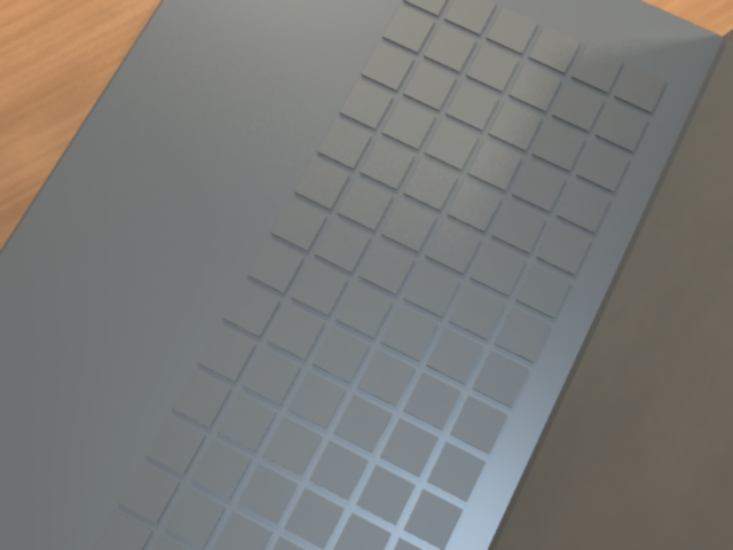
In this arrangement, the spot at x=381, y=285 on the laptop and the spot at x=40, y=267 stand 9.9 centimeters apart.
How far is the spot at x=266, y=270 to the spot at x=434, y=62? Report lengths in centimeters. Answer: 8.4 centimeters
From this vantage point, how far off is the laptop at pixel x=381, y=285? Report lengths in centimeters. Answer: 29.1 centimeters
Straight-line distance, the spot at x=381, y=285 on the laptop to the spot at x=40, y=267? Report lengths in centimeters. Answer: 9.9 centimeters
